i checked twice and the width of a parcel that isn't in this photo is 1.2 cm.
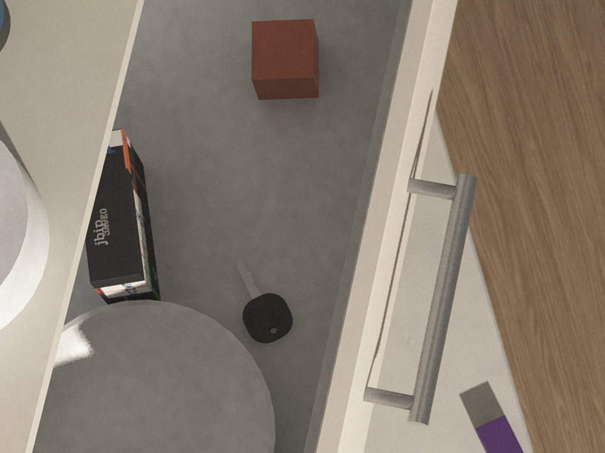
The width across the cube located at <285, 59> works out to 3.8 cm.
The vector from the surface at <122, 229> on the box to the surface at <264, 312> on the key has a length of 10 cm.
